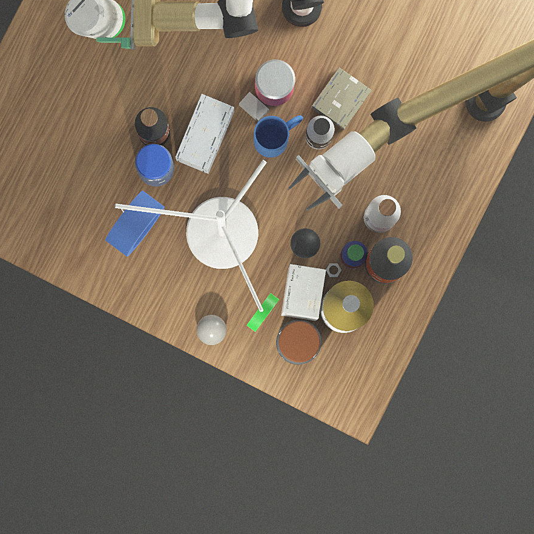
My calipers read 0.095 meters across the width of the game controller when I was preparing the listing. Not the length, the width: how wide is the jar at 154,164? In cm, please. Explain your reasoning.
Depth ~ 399.0 cm
Edge pixels: (136, 171), (172, 159)
Size in the image = sqrt((172 - 136)**2 + (171 - 159)**2) = 38 px
Focal length ~ 2170 px
True size = depth * size in the image / focal length = 399.0 * 38 / 2170 = 7.0 cm
